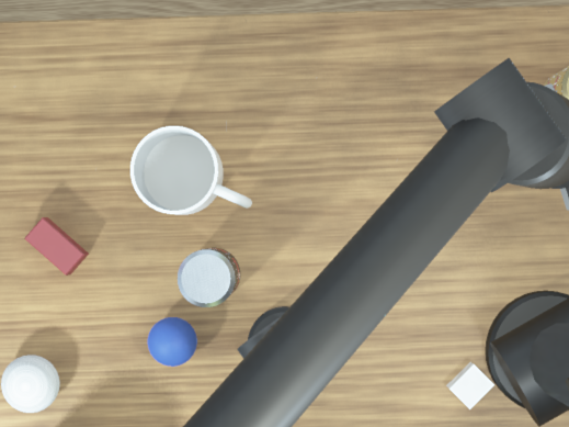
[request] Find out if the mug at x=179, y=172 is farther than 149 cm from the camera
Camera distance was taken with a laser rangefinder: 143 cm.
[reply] nope
